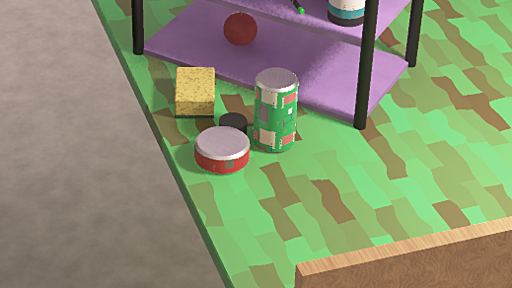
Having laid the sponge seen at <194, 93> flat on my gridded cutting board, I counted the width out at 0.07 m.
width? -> 0.07 m
